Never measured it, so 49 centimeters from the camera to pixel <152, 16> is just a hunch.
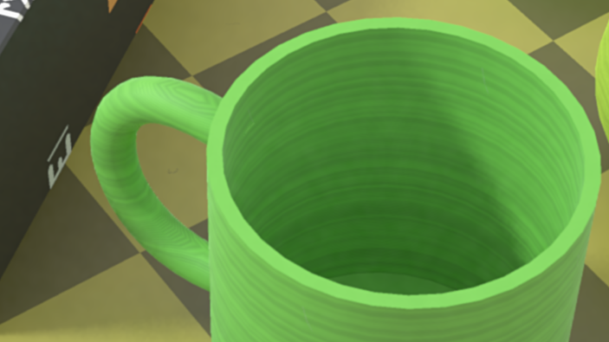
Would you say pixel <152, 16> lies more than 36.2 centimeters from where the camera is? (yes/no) Yes.
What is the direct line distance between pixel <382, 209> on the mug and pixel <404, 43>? 5.3 centimeters.
